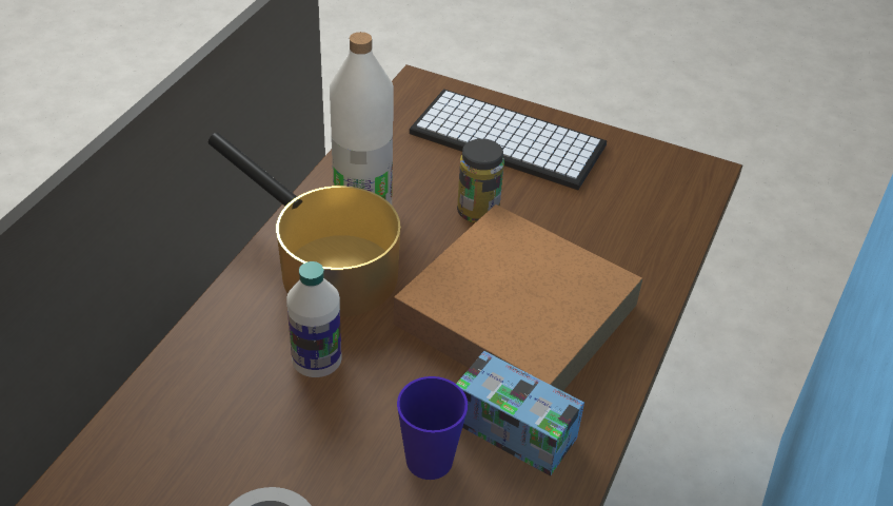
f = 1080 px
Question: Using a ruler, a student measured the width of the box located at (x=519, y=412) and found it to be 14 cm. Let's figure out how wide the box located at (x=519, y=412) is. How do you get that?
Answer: True size: about 14.0 cm (given)
So the width is 14.0 cm.
